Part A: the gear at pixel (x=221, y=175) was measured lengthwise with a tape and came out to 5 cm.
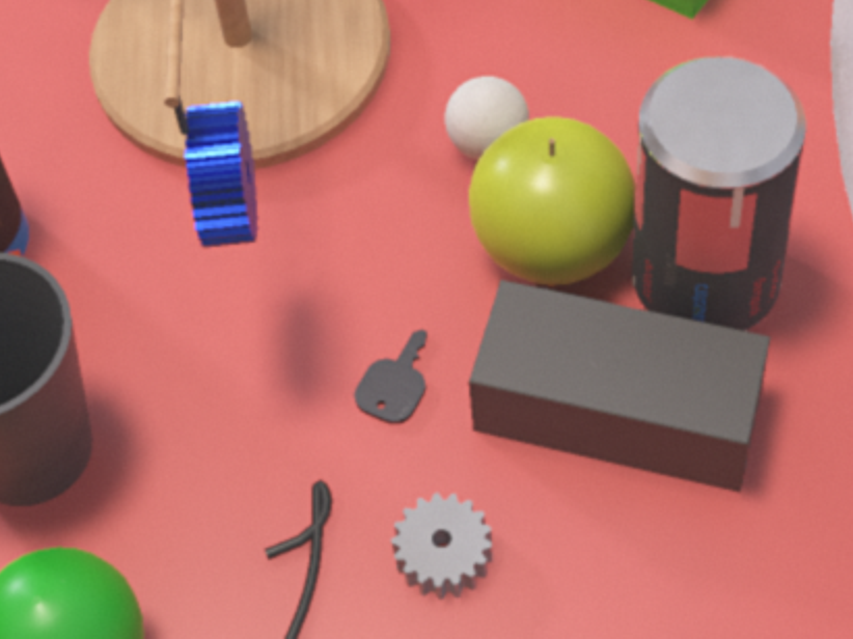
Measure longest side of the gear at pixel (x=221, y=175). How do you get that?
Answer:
Physical size = 5.0 cm (from the question)
No estimate is needed, so the answer is 5.0 cm.
